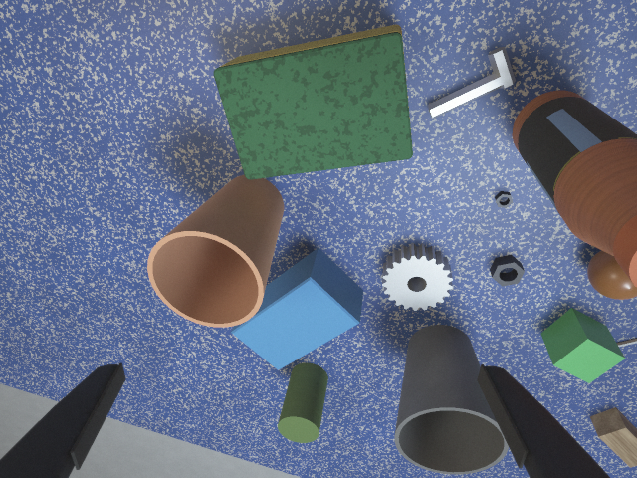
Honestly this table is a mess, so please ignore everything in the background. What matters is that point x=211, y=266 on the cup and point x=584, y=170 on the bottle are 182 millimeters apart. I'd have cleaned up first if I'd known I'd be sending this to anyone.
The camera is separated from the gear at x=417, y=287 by 269 millimeters.
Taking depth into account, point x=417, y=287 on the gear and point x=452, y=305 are 34 millimeters apart.
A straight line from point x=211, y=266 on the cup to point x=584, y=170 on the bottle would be 182 millimeters long.
